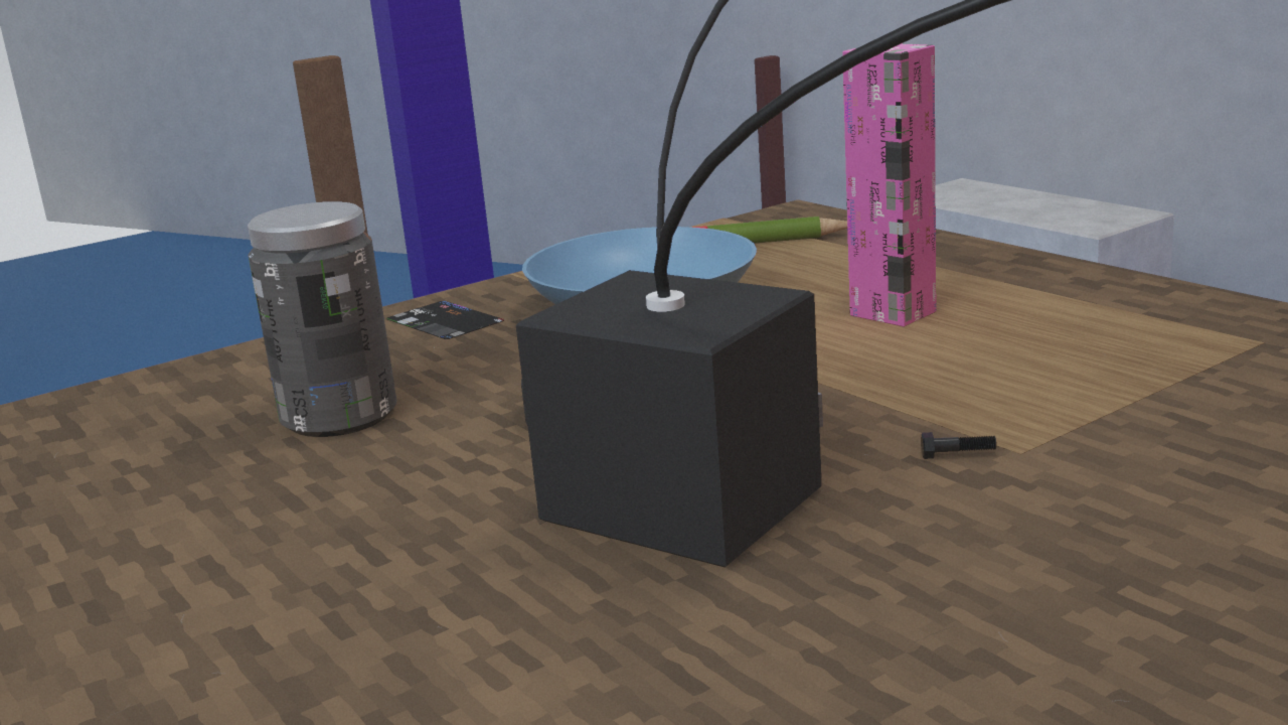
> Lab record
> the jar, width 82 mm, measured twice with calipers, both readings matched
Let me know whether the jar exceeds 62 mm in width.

Yep

